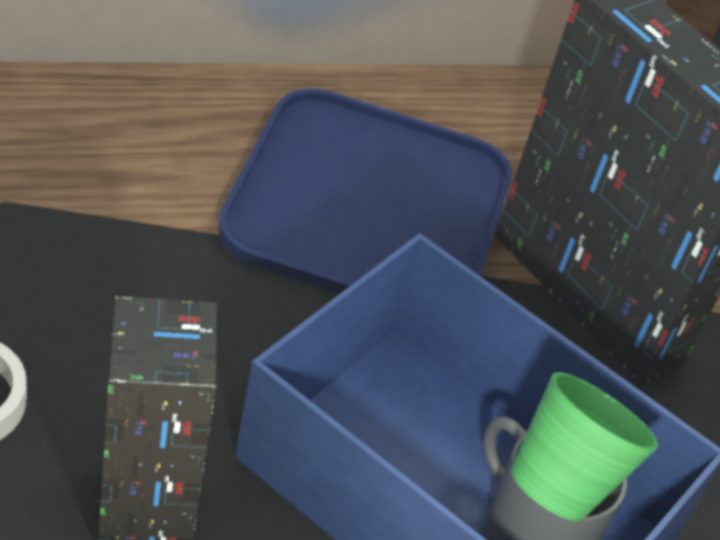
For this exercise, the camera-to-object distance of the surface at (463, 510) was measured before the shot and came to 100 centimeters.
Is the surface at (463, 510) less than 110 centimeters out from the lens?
yes
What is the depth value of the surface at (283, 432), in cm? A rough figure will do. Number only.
94
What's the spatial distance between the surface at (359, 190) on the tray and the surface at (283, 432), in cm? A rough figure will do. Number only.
32
